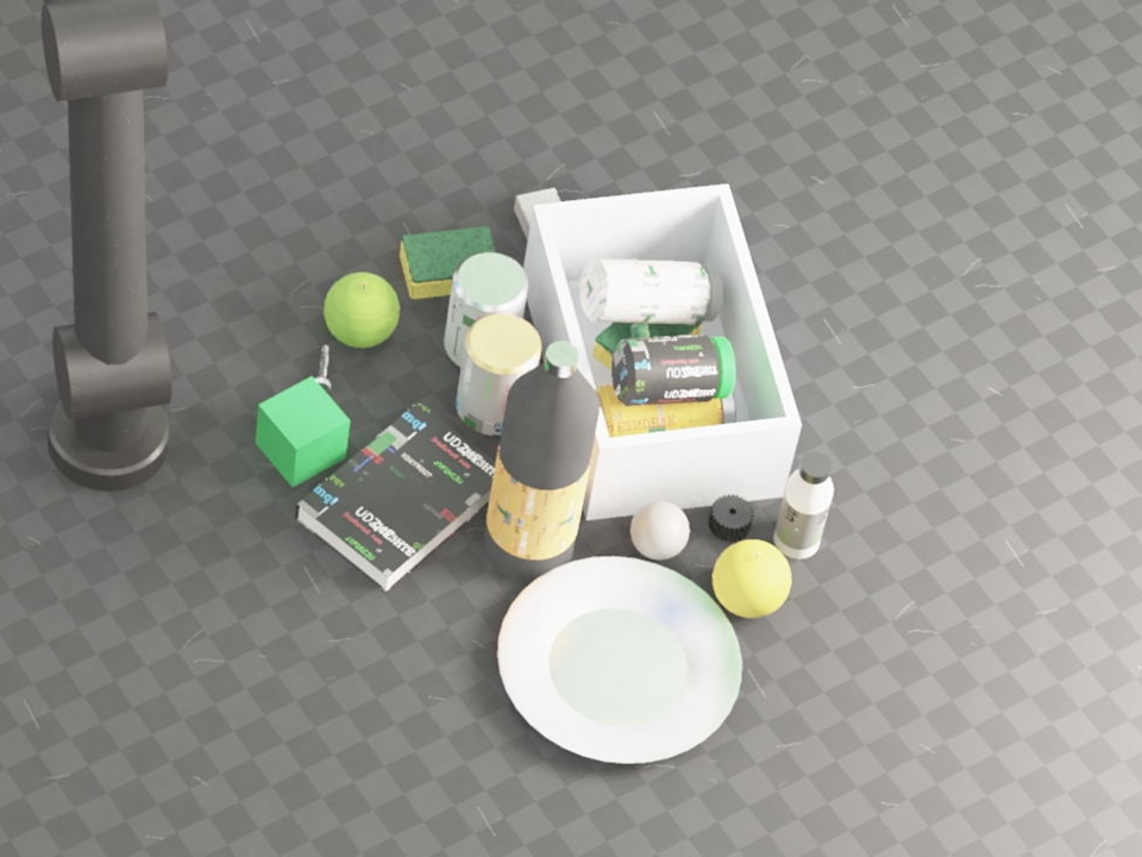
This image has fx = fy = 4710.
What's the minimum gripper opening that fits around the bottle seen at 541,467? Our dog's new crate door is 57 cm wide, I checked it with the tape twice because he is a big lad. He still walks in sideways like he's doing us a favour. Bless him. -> approx. 9 cm
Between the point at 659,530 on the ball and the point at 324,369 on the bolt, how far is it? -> approx. 38 cm
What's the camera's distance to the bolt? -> approx. 467 cm
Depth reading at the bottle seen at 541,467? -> approx. 440 cm
